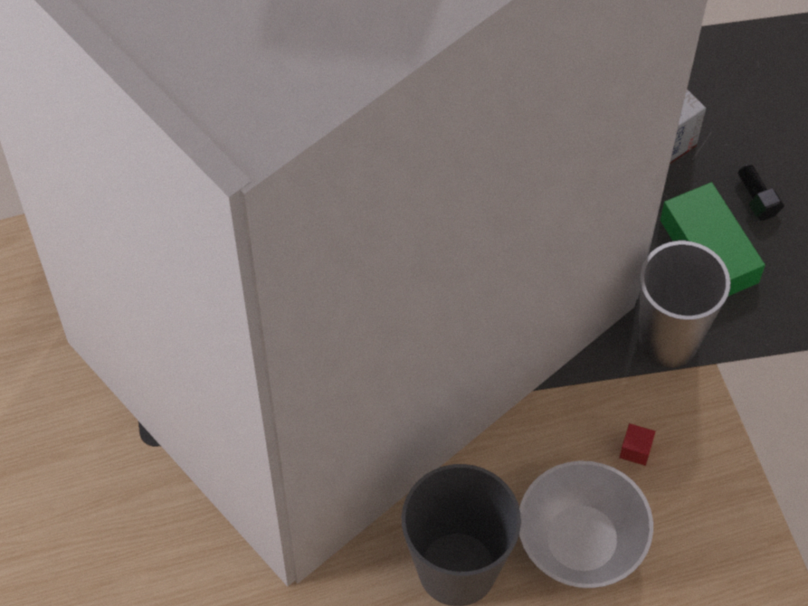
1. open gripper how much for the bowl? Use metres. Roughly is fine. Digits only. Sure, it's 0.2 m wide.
0.2
